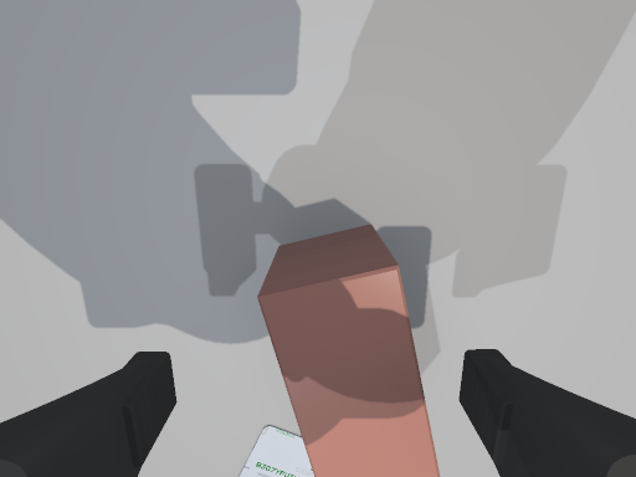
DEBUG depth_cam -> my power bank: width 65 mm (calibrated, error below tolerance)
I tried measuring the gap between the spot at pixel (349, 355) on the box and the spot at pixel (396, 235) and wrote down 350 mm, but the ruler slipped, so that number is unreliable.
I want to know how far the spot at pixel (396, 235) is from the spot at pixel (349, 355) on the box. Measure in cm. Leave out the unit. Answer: 5.6
